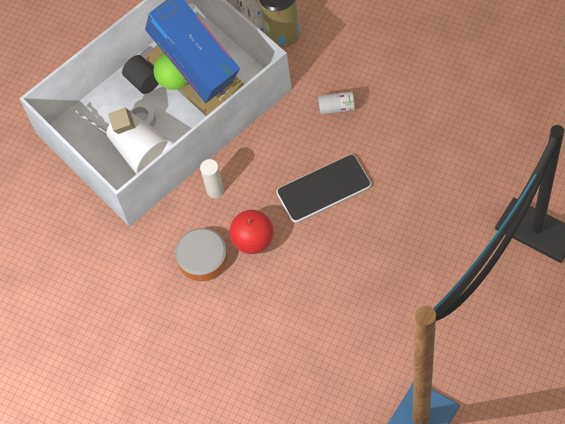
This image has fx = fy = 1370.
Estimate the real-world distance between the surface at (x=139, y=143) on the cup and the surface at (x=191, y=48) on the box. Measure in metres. approx. 0.19 m
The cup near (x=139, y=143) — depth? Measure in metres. approx. 2.3 m
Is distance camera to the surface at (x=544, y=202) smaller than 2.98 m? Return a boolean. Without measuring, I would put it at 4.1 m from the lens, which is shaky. true
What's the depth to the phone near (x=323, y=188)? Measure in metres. approx. 2.32 m
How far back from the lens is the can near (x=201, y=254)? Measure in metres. approx. 2.25 m
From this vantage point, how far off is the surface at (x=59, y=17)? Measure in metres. approx. 2.53 m
